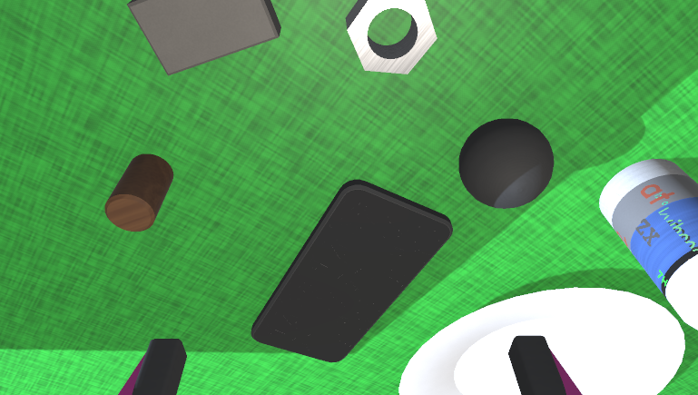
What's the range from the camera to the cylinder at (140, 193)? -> About 21.3 centimeters.
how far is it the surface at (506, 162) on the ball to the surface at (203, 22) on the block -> About 13.8 centimeters.
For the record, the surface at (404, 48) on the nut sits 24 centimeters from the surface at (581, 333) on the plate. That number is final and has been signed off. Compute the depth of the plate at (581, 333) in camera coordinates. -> About 31.9 centimeters.
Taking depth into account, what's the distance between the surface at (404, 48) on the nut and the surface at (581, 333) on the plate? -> 24 centimeters.
